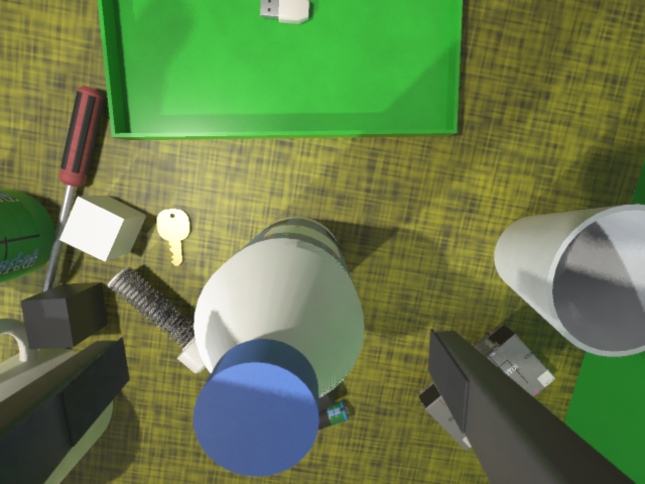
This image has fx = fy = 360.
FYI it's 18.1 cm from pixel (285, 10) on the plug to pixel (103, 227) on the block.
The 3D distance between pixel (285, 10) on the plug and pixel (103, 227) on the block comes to 18.1 cm.
